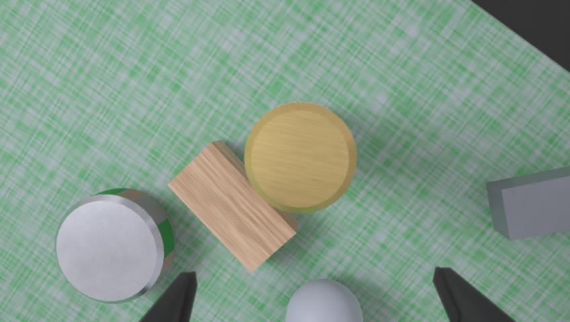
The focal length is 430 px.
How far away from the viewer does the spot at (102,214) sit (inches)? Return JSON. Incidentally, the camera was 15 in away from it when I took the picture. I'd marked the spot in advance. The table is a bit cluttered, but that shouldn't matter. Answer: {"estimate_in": 15}
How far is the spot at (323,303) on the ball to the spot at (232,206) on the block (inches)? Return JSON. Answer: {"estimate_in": 4.5}
